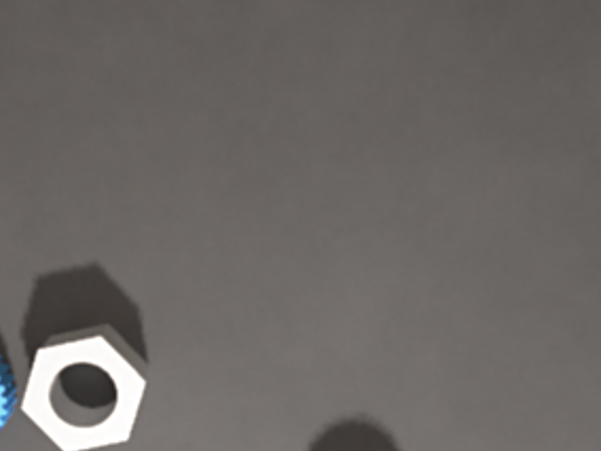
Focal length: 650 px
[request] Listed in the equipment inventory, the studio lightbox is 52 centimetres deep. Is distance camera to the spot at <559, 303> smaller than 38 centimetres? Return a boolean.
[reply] True
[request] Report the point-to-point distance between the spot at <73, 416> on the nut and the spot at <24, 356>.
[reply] 3 centimetres.
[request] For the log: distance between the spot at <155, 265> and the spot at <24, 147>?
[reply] 6.3 centimetres.
